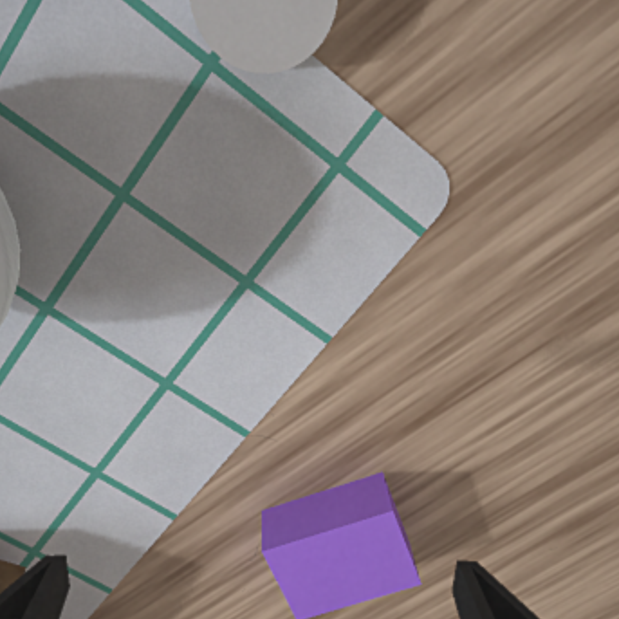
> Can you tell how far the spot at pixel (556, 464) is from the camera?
Roughly 18.9 cm
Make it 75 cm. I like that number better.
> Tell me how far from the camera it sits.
Roughly 18.9 cm
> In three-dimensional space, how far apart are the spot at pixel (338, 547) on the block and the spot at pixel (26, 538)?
Roughly 9.2 cm
